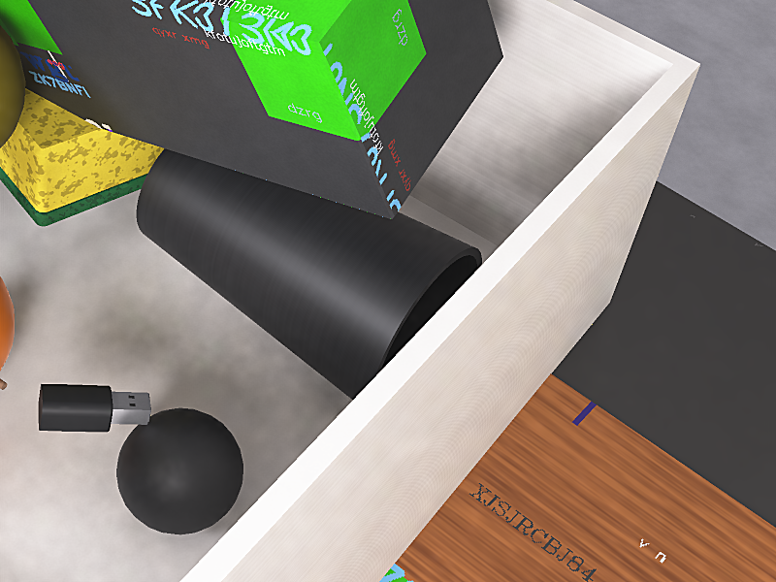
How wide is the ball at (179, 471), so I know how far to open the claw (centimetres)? 3.9
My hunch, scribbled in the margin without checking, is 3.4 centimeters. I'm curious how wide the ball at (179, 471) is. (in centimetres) 3.9
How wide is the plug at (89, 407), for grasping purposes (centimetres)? 1.4
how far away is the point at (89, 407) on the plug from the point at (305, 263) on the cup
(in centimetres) 8.5
